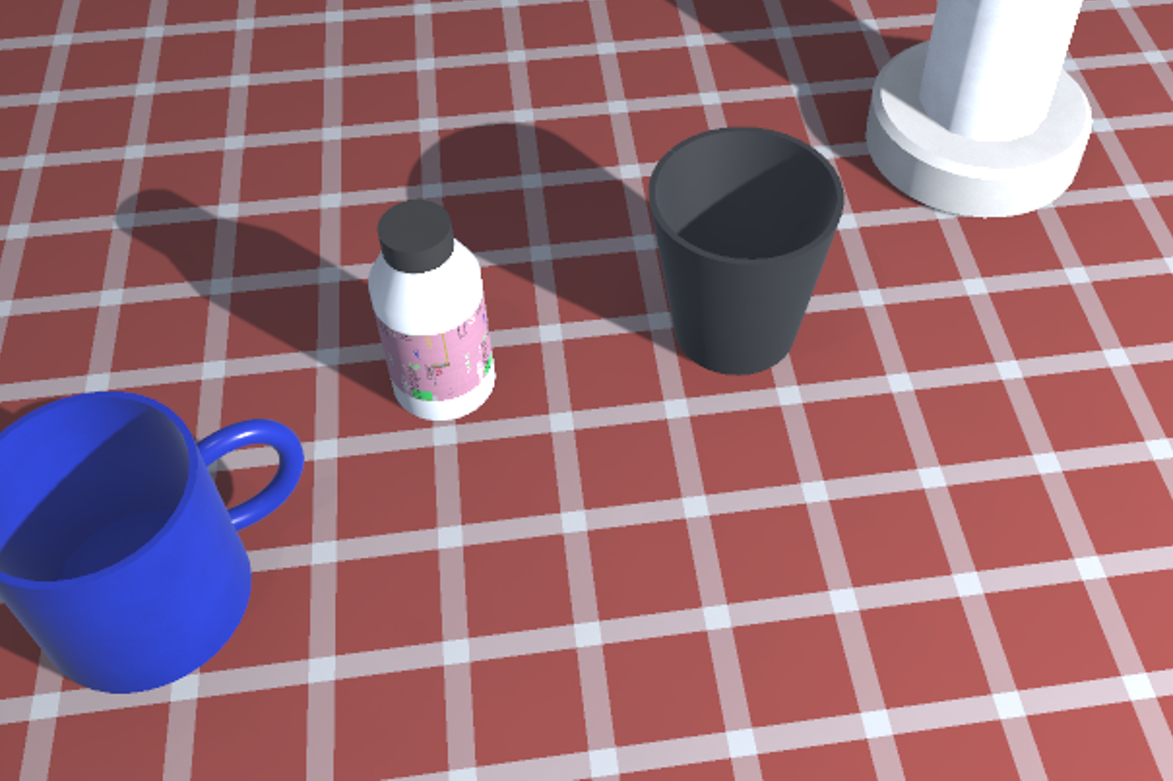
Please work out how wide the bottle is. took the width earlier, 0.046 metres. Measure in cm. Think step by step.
Actual size ≈ 4.6 cm (your figure)
So the width is 4.6 cm.
